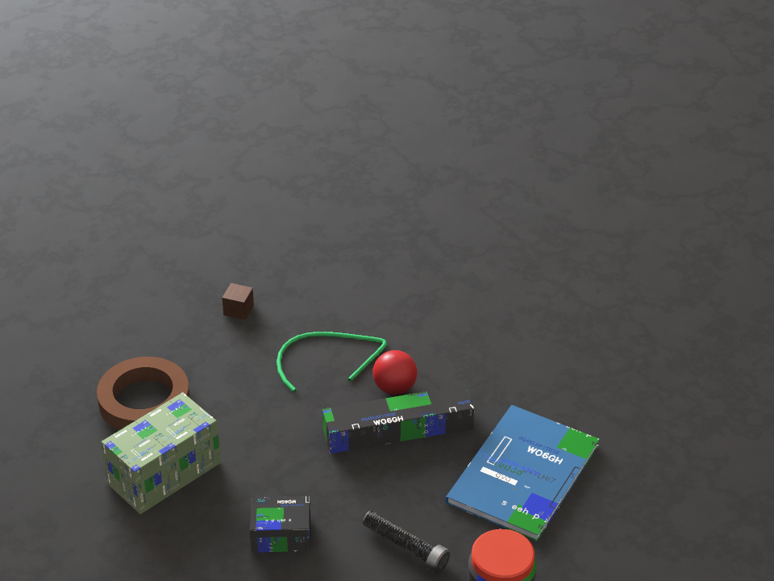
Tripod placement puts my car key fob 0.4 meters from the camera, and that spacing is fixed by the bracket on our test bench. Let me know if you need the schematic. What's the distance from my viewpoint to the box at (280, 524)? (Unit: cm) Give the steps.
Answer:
True span ≈ 6.9 cm
Opposite edges: (249, 525), (309, 523)
Span in pixels = √((309 - 249)² + (525 - 523)²) = 60 px
Focal length ≈ 1650 px
Distance from the camera = focal length · true span / span in pixels = 1650 · 6.9 / 60 = 189.8 cm
